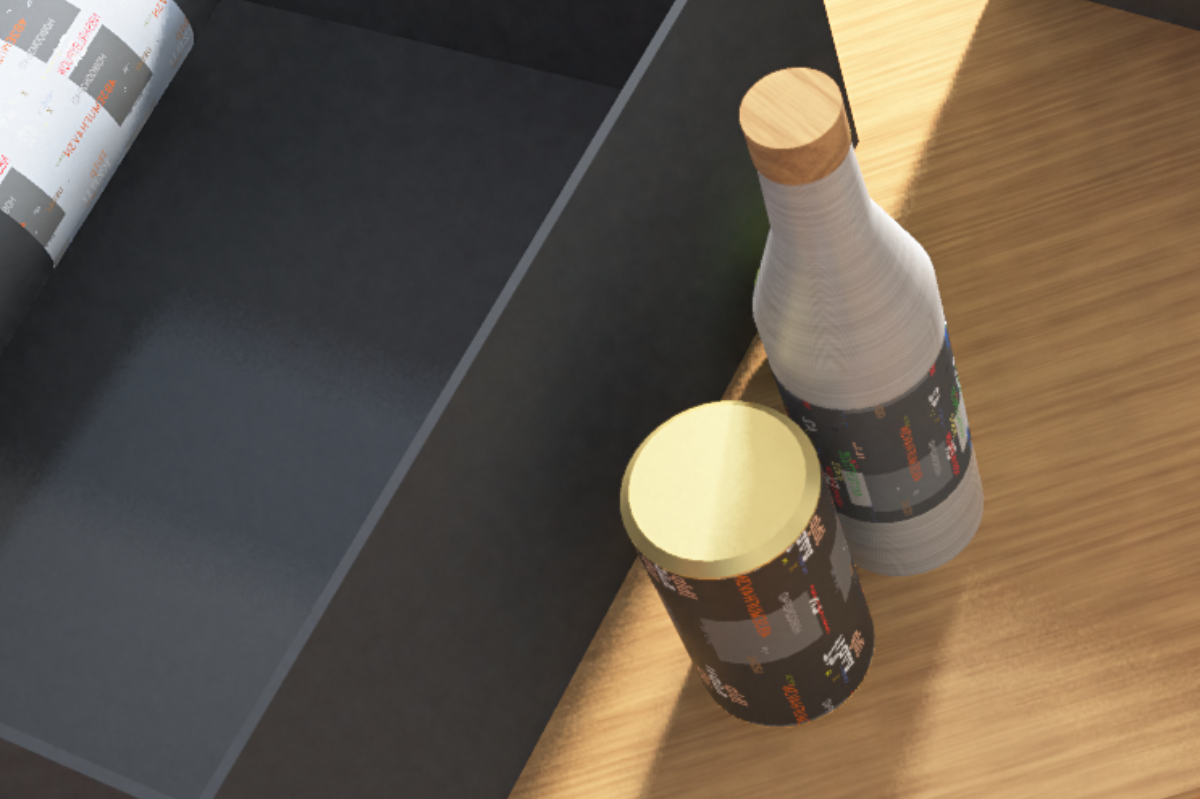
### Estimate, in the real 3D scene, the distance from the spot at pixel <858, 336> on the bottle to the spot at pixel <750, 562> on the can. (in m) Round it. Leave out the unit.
0.08

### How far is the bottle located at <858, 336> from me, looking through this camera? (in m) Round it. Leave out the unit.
0.68

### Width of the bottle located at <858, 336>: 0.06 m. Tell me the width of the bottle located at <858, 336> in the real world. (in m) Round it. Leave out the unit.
0.06

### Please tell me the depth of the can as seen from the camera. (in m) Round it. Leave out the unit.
0.72

